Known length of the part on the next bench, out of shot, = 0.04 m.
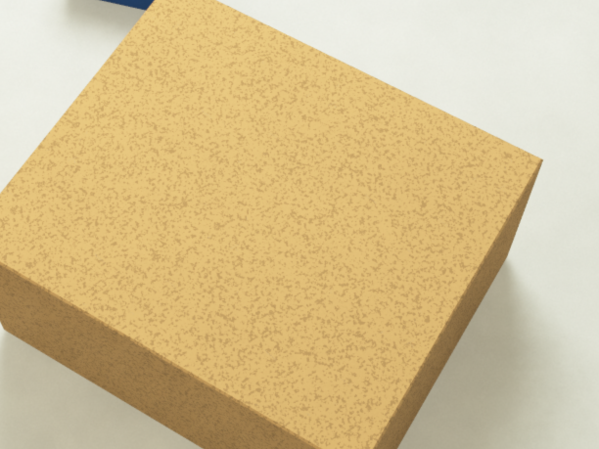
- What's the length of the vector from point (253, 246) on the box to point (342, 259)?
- Approximately 0.034 m
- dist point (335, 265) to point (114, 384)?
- Approximately 0.116 m
